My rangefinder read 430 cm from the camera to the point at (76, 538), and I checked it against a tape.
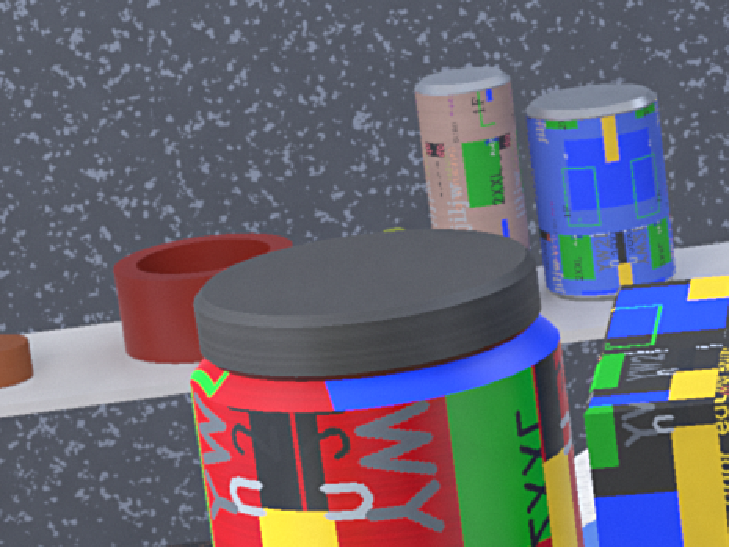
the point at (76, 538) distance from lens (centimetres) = 430
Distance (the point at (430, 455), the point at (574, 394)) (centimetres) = 337.5
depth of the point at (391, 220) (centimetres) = 422.3
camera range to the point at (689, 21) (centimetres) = 418.1
